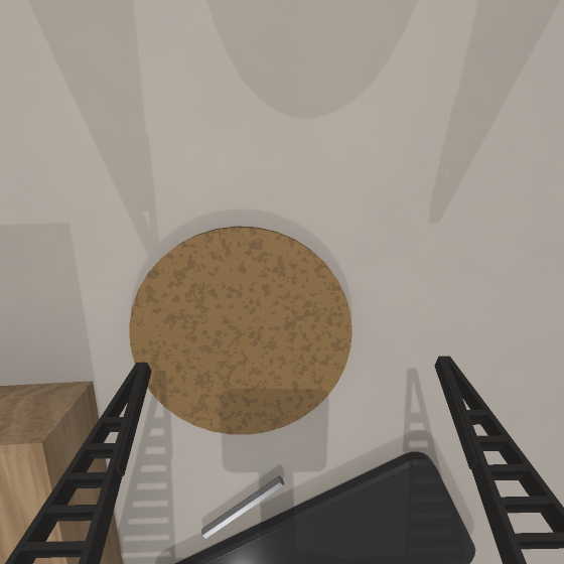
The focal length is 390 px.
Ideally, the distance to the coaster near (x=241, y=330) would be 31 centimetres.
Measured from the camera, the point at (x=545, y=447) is 19 centimetres away.
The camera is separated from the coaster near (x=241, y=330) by 16 centimetres.
